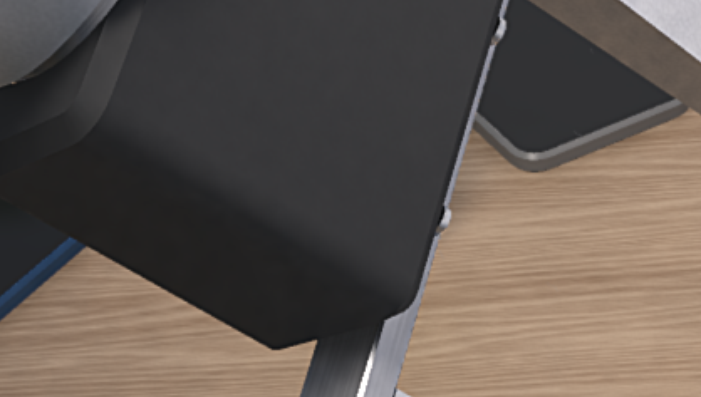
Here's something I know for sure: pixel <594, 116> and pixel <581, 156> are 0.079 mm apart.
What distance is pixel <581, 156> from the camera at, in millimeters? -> 829 mm
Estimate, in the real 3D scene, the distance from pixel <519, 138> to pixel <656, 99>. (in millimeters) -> 52 mm
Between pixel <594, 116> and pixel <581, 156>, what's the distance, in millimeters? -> Roughly 16 mm. The 0.079 mm figure must have the wrong number or unit.
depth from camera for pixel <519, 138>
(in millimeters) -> 828 mm
